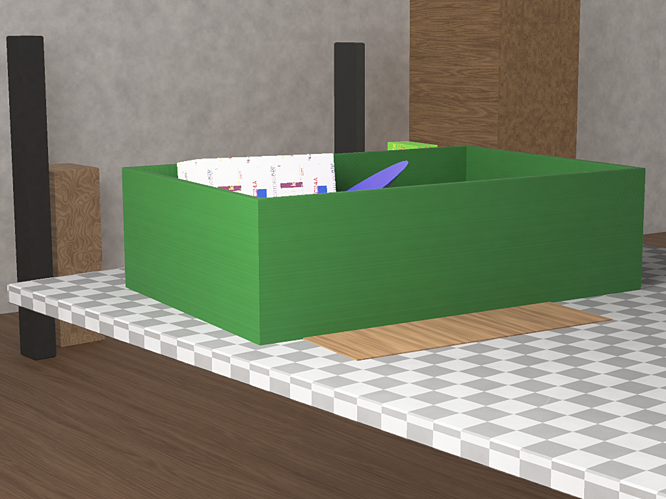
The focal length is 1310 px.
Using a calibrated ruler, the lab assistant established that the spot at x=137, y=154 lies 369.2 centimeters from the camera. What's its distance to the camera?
369.2 centimeters
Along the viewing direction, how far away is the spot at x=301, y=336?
118.9 centimeters
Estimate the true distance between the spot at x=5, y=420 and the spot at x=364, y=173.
131.2 centimeters
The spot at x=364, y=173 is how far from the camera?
155.7 centimeters
